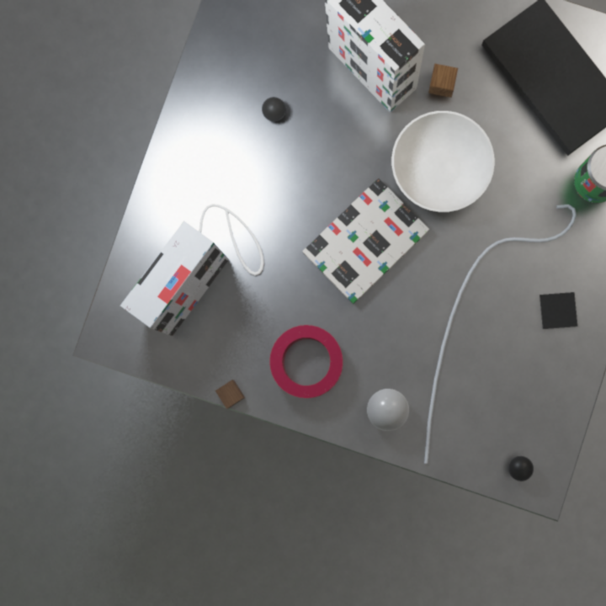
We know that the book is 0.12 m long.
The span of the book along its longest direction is 0.12 m.
